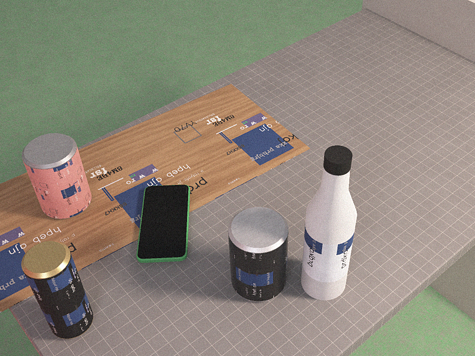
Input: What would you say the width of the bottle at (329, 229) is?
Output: about 58 millimetres
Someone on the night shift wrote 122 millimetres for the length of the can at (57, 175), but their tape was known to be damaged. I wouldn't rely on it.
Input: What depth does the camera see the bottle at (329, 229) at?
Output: about 674 millimetres
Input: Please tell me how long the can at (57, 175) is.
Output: about 126 millimetres
